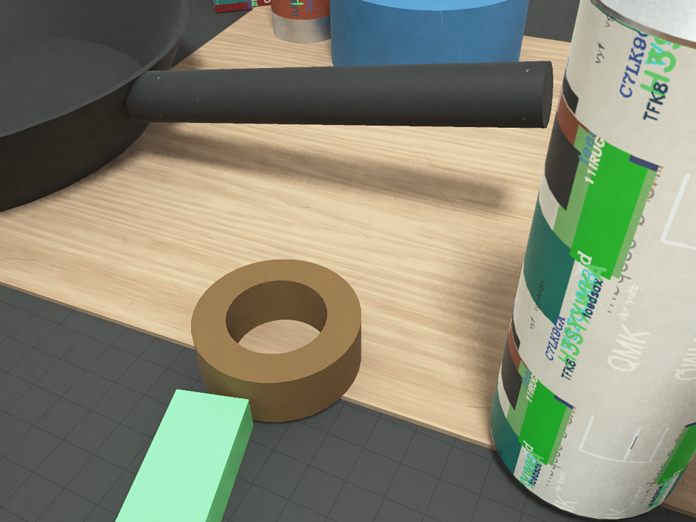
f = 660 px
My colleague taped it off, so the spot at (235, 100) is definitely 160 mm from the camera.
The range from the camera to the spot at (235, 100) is 160 mm.
